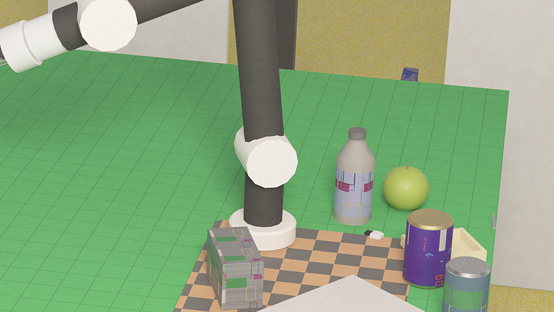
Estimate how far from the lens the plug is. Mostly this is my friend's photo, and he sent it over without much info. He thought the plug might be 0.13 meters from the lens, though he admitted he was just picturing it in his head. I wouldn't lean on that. 2.77 meters
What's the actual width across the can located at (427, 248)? 0.07 meters
